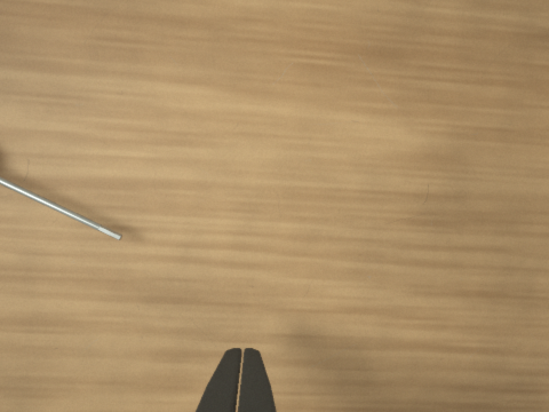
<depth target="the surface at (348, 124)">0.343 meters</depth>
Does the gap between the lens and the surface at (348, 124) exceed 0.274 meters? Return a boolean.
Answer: true
